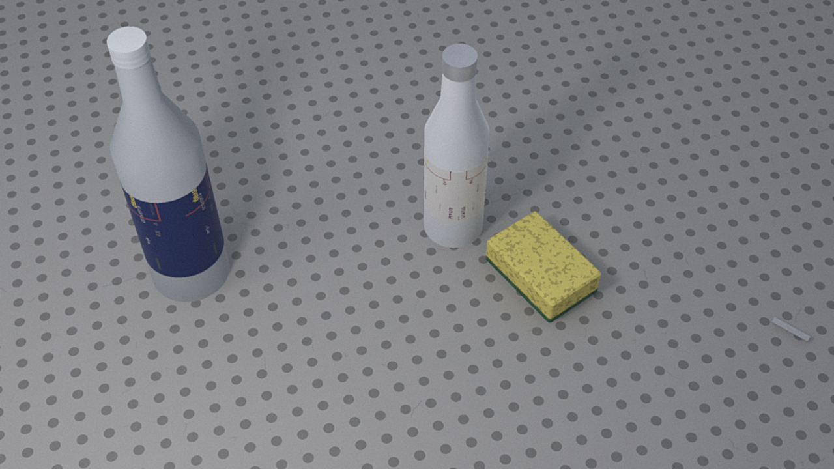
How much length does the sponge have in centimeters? 10.2
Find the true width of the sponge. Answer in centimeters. 6.9
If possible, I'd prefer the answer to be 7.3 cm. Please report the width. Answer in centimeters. 6.9
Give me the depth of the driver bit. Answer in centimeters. 102.6
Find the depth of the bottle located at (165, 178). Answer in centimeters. 91.4
